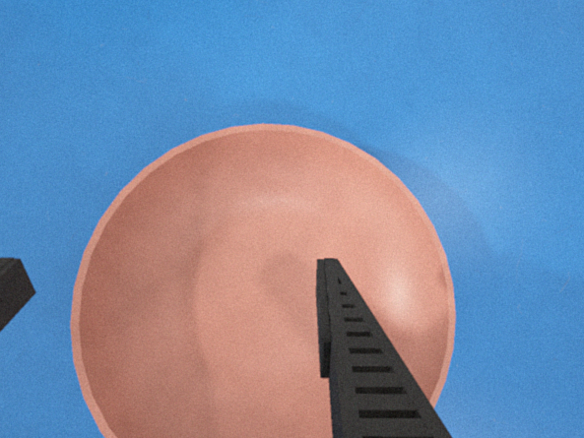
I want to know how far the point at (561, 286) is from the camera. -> 8.3 inches or so.
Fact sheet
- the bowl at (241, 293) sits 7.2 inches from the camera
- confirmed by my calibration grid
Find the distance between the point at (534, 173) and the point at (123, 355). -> 9.5 inches
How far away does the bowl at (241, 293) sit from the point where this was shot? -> 7.2 inches from the camera.
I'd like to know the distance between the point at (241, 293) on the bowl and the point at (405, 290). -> I get 3.1 inches.
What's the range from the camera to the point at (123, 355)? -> Depth: 6.2 inches.
